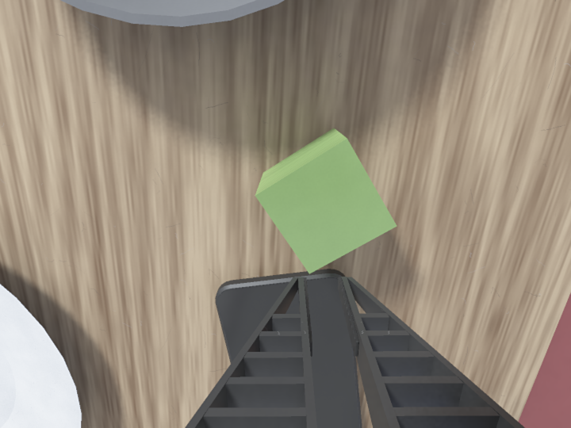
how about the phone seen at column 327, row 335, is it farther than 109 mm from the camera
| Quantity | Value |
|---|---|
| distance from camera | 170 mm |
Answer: Yep
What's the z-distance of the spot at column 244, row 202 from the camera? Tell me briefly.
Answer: 154 mm.
